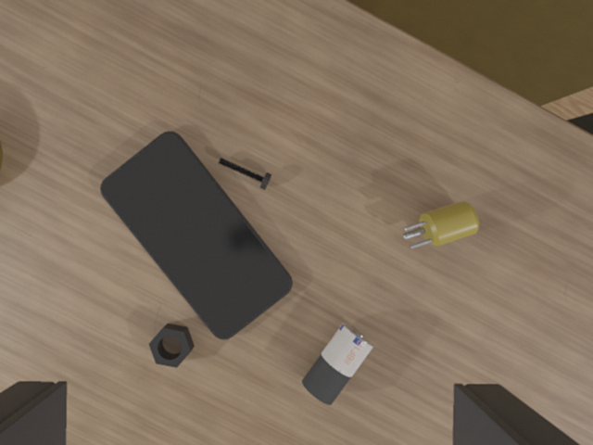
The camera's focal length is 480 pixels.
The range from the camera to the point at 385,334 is 35 cm.
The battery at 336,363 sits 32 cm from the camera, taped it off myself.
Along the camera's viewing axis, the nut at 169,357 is 34 cm out.
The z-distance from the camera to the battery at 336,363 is 32 cm.
